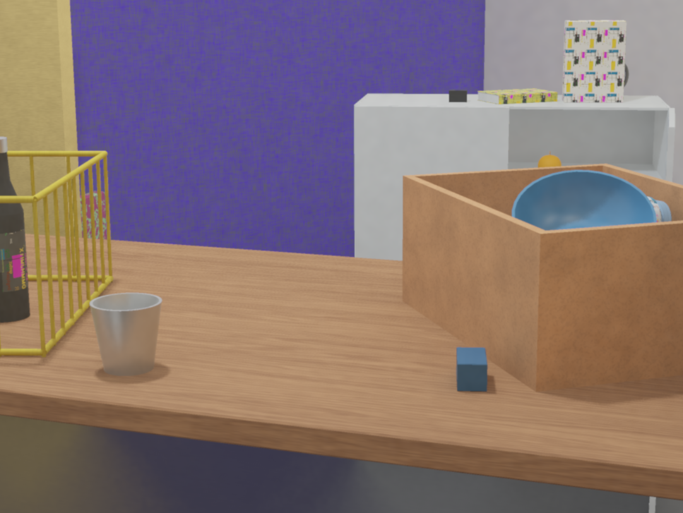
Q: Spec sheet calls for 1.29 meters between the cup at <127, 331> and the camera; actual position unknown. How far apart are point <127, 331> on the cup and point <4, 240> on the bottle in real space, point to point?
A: Roughly 0.3 meters
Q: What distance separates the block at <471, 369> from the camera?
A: Roughly 1.35 meters
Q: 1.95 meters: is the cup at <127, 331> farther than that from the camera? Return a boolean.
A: False
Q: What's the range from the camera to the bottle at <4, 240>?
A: Roughly 1.61 meters
